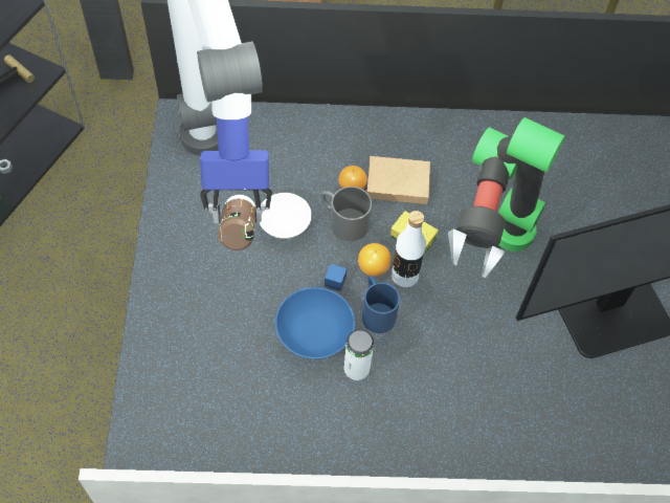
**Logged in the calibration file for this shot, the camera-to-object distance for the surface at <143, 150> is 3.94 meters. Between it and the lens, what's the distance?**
3.94 meters

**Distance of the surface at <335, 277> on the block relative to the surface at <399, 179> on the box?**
approx. 0.4 meters

